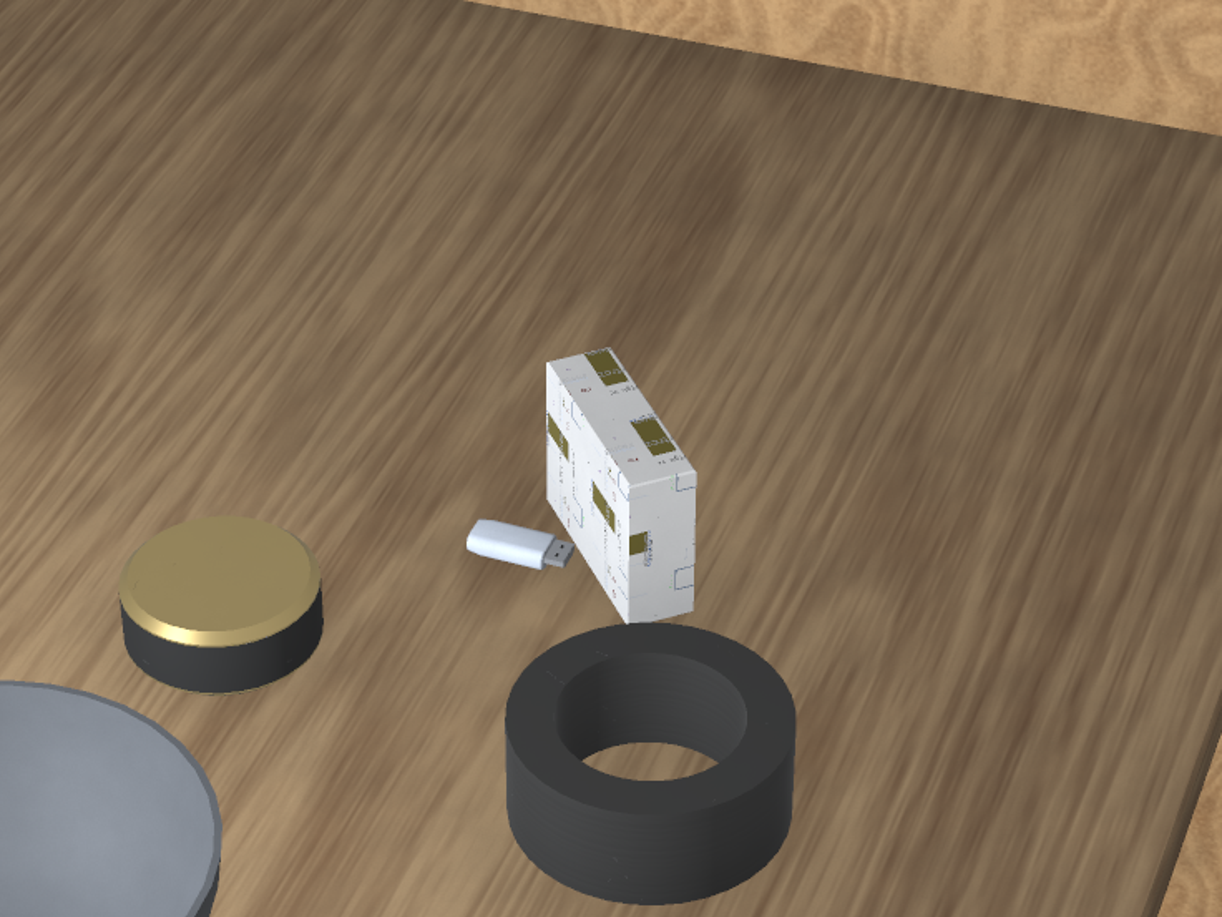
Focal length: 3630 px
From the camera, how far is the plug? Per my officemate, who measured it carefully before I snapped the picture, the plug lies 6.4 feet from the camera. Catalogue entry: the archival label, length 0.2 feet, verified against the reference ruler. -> No need to estimate: it's 6.4 feet.
